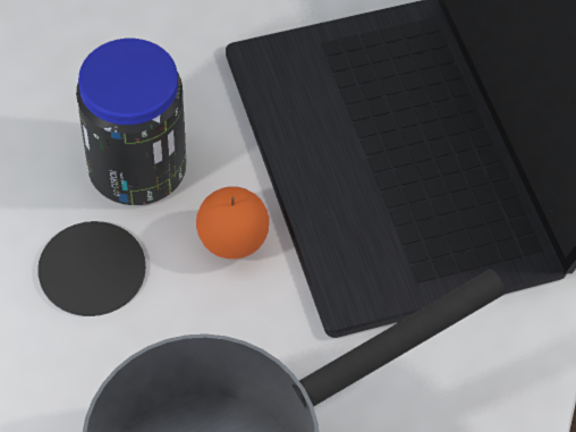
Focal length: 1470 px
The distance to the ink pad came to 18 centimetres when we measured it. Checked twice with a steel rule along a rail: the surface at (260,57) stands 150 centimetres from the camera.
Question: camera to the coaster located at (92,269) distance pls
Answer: 137.1 centimetres

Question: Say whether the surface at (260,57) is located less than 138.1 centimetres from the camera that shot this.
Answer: no

